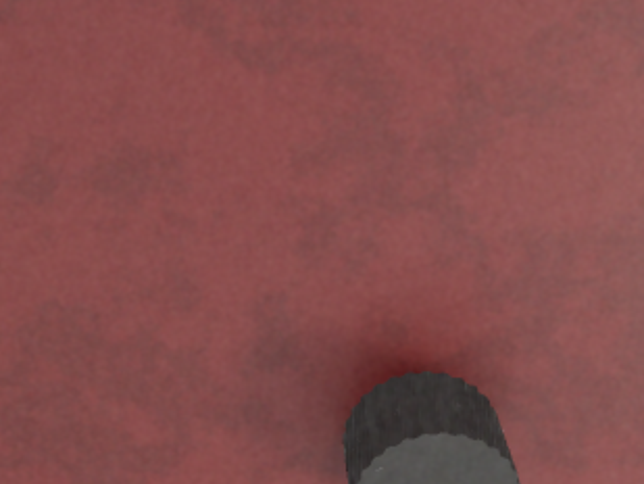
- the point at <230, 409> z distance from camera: 314 mm
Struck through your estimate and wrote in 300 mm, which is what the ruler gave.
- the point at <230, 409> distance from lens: 300 mm
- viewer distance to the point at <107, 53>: 259 mm
